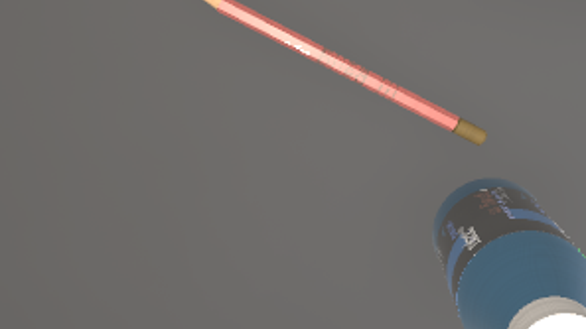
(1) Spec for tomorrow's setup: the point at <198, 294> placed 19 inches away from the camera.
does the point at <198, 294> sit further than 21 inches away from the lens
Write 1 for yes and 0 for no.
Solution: 0
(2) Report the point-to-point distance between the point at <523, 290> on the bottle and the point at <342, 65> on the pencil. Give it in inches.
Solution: ~4.9 inches
